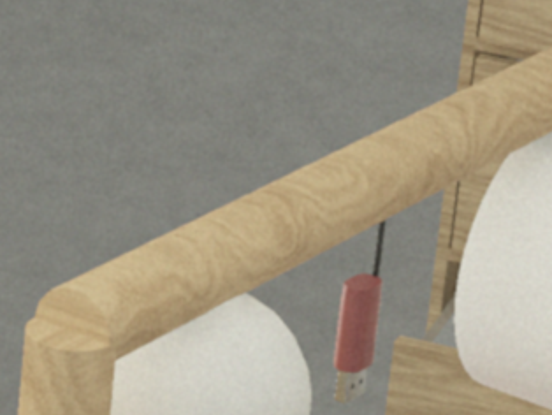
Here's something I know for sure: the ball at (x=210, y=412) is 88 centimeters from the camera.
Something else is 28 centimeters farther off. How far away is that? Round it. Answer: 116 centimeters.
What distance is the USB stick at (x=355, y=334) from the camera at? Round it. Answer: Approx. 97 centimeters.
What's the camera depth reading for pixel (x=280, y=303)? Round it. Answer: Approx. 305 centimeters.
